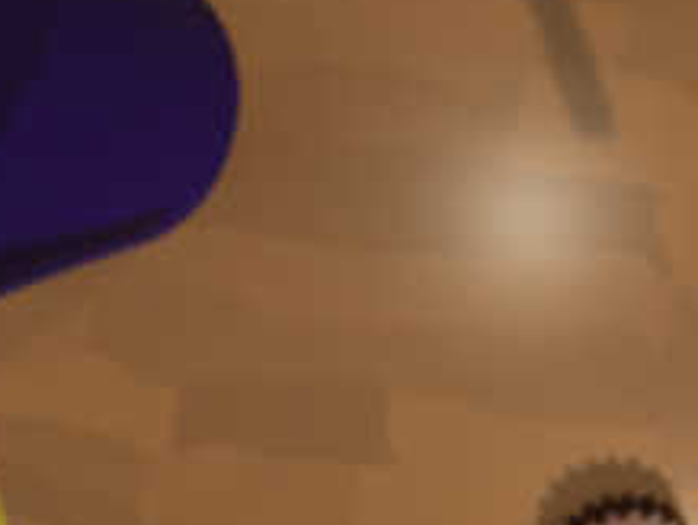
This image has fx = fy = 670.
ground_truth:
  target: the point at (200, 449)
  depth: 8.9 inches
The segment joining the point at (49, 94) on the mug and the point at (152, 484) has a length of 6.5 inches.
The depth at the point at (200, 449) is 8.9 inches.
